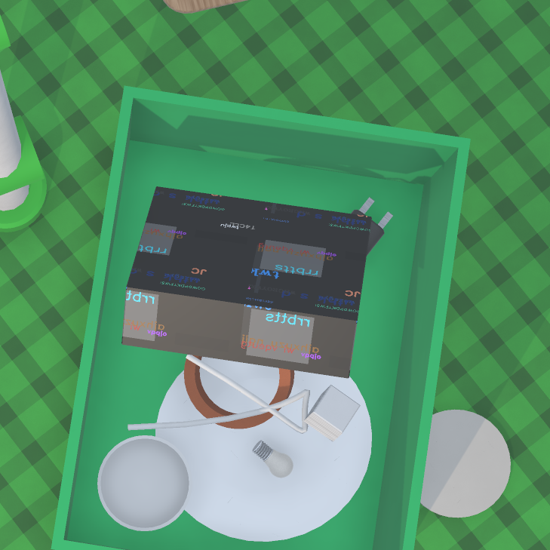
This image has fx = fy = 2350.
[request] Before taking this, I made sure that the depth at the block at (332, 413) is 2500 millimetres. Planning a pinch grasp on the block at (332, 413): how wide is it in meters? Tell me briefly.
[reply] 0.04 meters wide.
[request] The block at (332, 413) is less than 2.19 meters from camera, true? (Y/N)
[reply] N
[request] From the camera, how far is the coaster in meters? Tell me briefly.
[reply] The depth is 2.7 meters.
